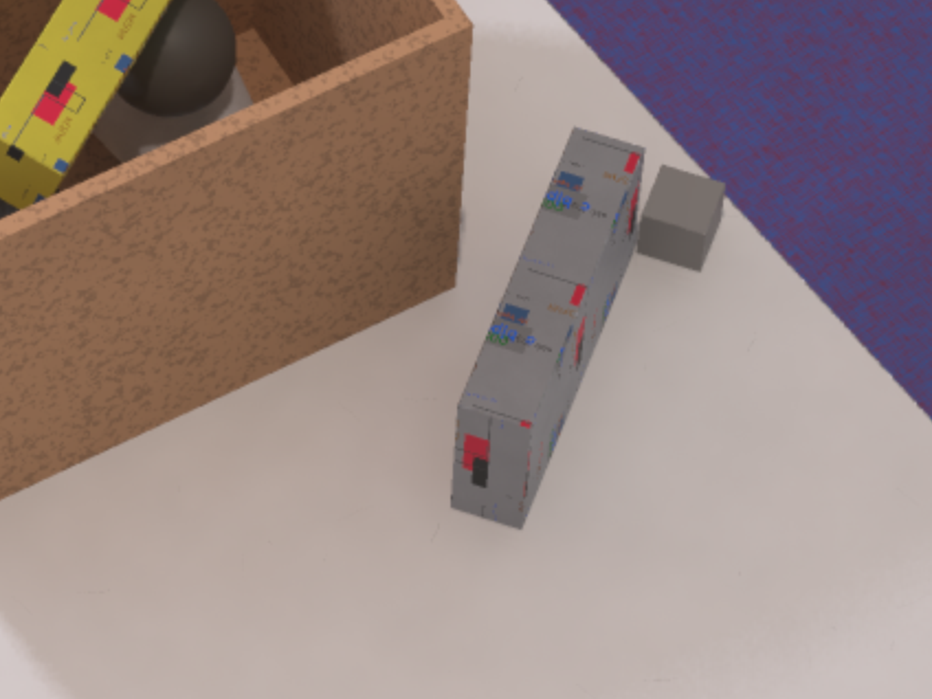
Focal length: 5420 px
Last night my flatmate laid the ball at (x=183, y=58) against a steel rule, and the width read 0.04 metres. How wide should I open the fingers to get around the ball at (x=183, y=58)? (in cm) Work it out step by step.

True span ≈ 4.0 cm (as stated)
There's nothing to calculate: the width is 4.0 cm.
